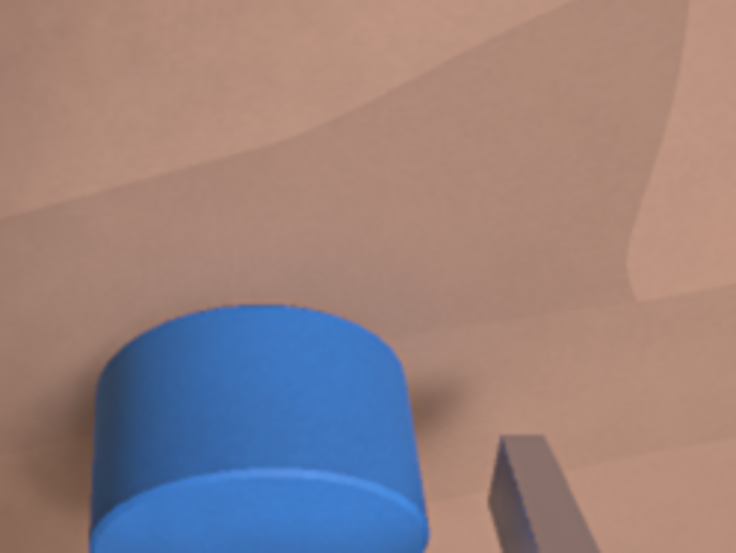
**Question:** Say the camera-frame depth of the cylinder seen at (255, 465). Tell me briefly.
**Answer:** 10.4 cm.

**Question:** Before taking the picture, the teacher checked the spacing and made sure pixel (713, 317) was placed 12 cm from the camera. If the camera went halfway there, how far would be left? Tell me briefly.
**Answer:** It works out to 6 cm.

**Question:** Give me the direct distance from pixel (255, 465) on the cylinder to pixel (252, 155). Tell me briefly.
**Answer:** Straight line: 2.8 cm.

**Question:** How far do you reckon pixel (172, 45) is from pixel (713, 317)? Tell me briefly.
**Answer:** I get 6.6 cm.

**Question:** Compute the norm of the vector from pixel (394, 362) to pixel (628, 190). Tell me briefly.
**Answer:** I get 3 cm.

